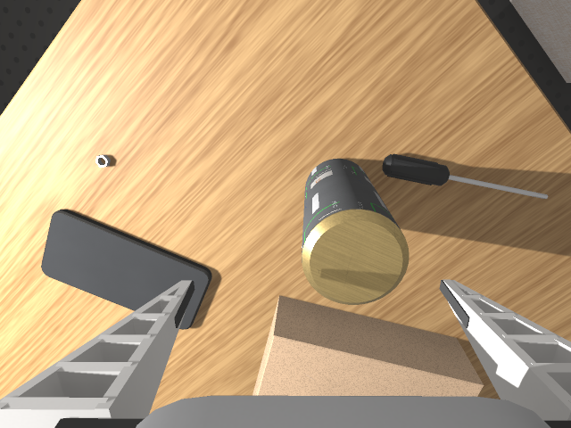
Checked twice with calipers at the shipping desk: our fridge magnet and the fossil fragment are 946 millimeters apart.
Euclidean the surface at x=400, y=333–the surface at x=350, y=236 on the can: 199 millimeters
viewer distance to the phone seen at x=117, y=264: 330 millimeters
